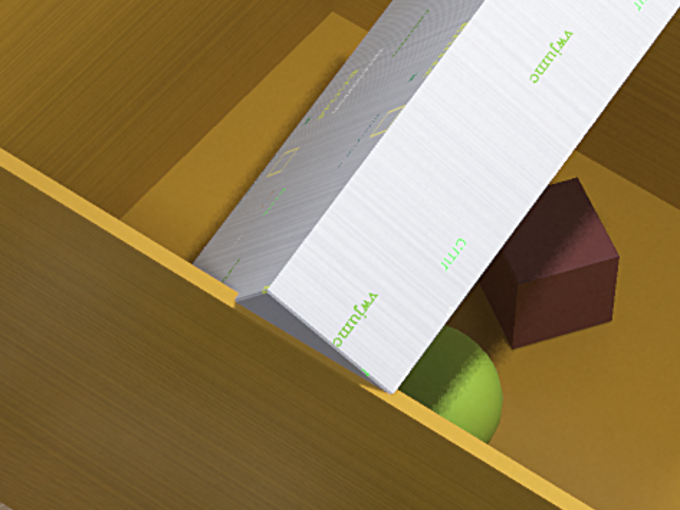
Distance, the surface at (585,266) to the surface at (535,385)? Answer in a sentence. The distance from the surface at (585,266) to the surface at (535,385) is 0.2 ft.
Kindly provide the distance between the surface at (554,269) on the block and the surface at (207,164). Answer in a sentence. The Euclidean distance from the surface at (554,269) on the block to the surface at (207,164) measures 0.6 ft.
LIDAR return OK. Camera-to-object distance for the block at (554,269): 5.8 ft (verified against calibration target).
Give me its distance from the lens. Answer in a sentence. Measured from the camera, the block at (554,269) is 5.8 ft away.
